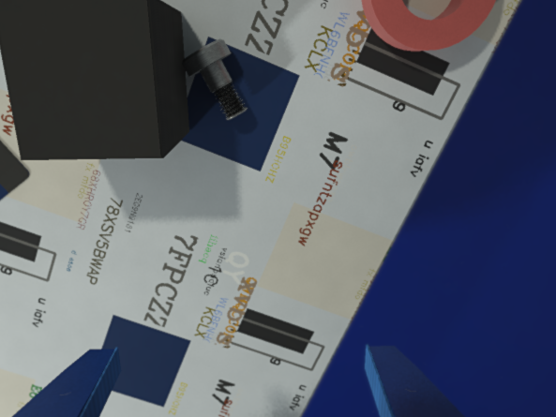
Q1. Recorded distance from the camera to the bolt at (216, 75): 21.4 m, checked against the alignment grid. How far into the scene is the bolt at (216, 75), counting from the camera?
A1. That 21.4 m doesn't fit this picture. I'd estimate 21.4 cm.

